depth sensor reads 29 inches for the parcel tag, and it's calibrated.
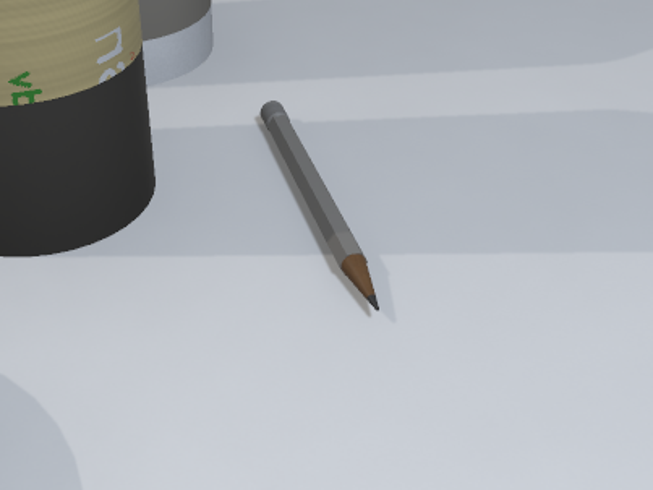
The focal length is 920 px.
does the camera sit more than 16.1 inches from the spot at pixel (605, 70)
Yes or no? no
